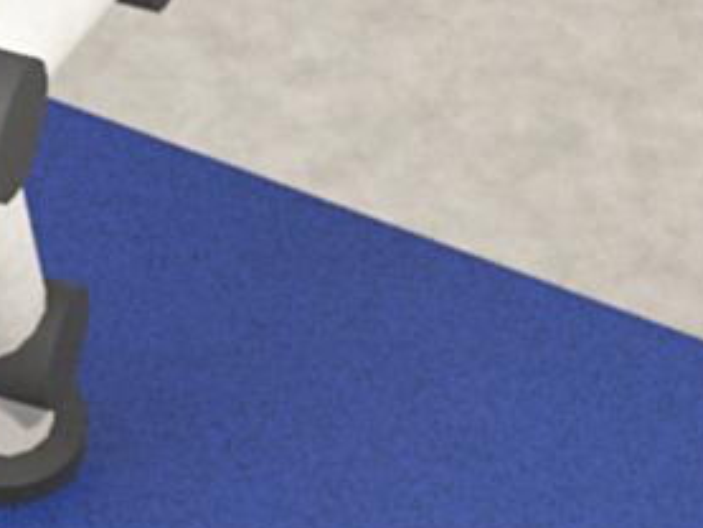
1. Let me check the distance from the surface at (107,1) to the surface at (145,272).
0.4 m
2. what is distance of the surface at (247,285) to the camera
2.21 m
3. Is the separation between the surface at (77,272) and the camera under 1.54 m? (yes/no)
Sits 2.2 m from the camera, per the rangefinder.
No
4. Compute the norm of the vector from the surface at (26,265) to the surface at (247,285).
0.39 m
